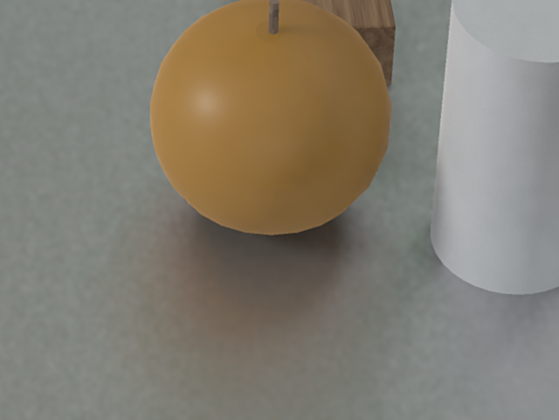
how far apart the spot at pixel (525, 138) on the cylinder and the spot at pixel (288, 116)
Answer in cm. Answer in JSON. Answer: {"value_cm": 6}
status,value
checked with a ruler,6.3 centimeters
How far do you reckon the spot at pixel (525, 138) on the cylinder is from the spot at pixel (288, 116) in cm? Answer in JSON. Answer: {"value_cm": 6.3}
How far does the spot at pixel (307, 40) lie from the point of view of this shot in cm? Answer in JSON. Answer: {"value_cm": 67.9}
